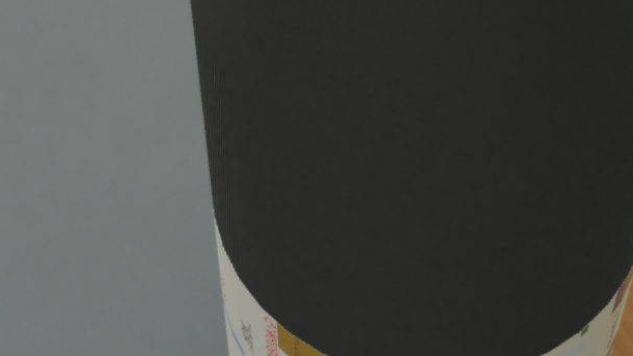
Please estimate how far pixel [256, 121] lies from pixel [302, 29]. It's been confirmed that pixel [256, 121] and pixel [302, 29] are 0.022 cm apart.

It looks closer to 0.022 m, so I'd double-check that 0.022 cm.

